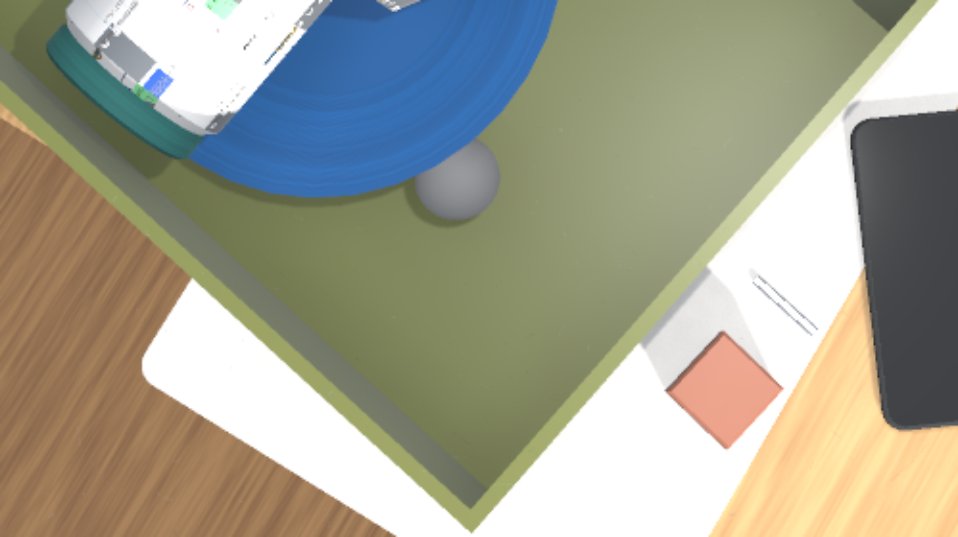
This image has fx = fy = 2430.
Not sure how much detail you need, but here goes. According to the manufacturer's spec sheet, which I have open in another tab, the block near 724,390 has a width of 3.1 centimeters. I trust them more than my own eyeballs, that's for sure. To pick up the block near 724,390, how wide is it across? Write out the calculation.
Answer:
Actual size ~ 3.1 cm (your figure)
There's nothing to calculate: the width is 3.1 cm.
